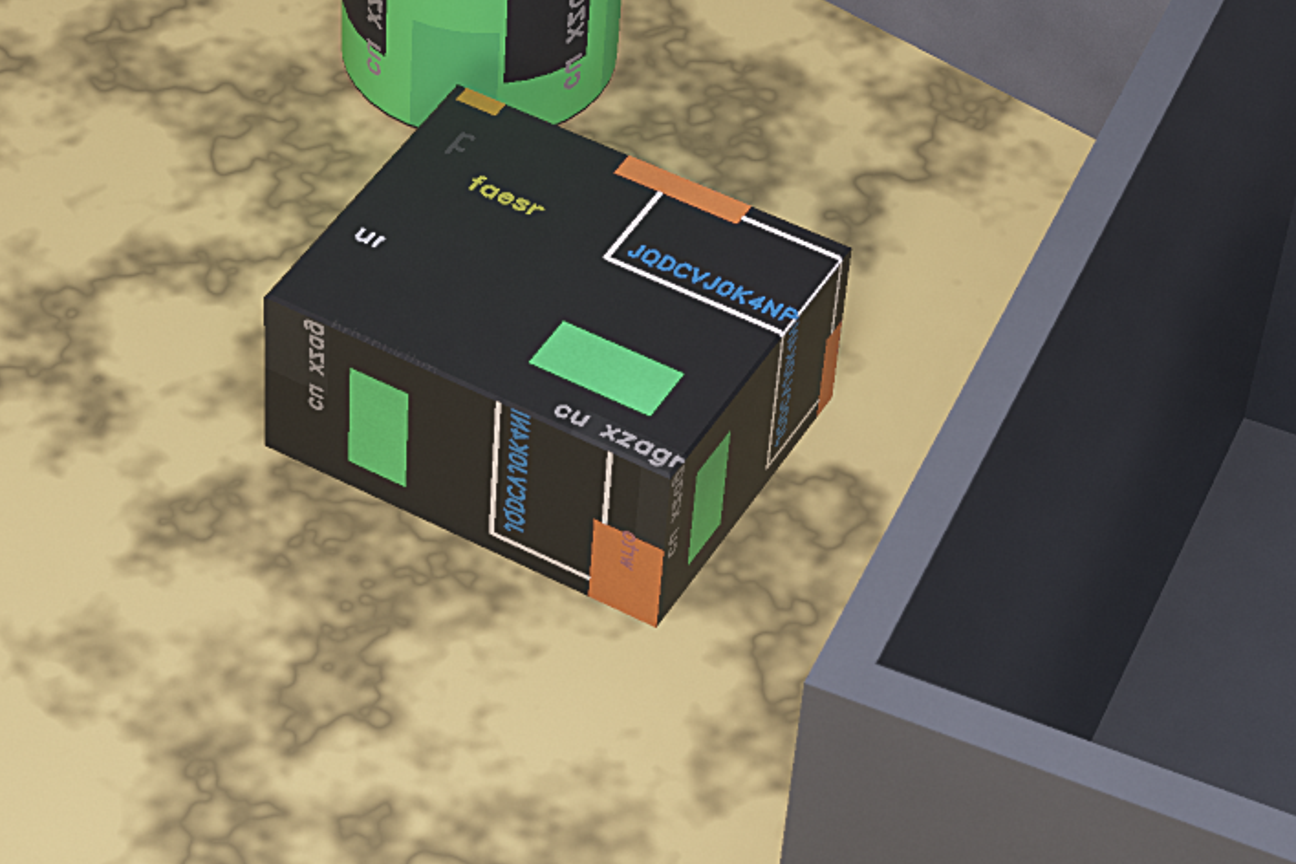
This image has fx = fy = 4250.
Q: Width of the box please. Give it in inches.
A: 4.4 inches
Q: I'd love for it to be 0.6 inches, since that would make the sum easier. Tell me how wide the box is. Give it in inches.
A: Just about 4.4 inches.
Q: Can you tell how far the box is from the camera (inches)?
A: Around 34.9 inches.
